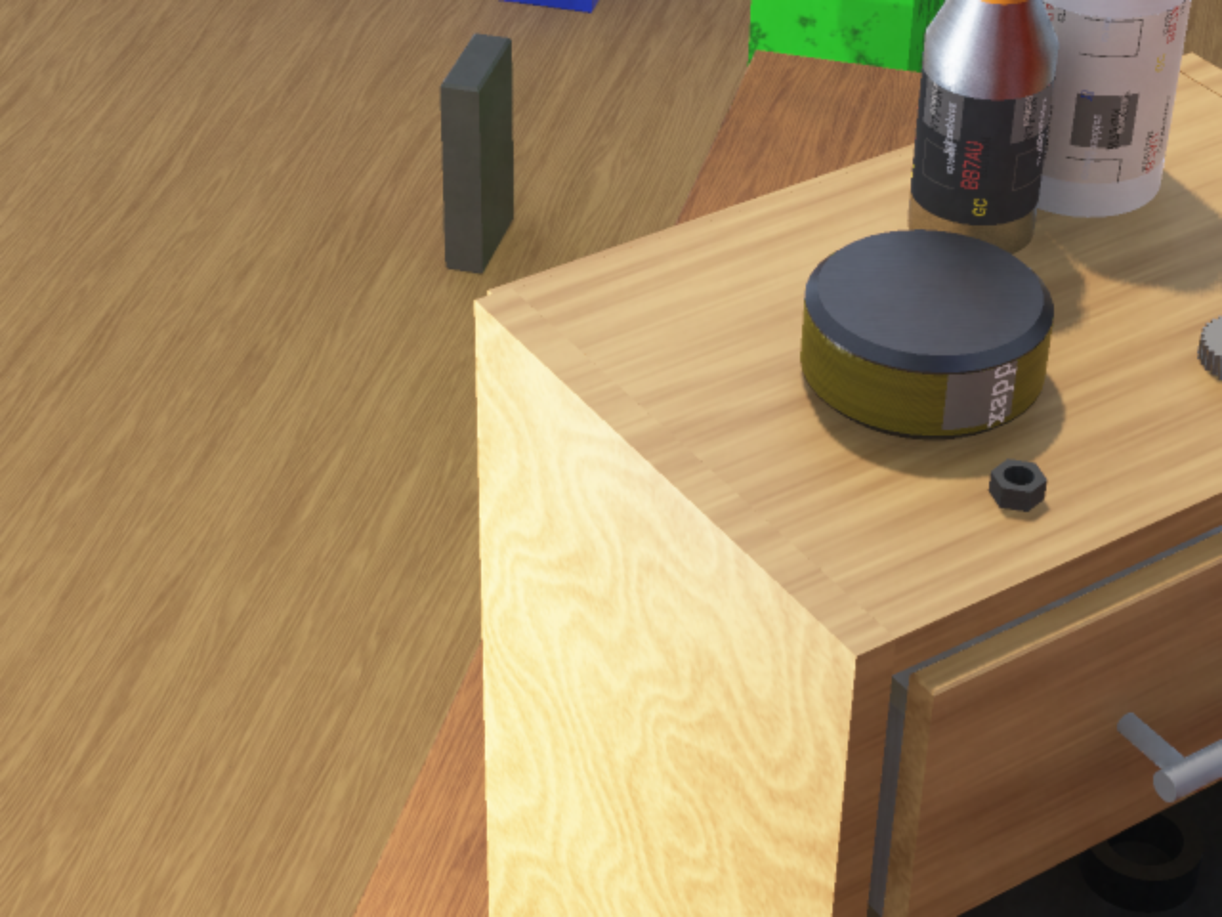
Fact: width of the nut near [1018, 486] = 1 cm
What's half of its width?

0.5 cm.

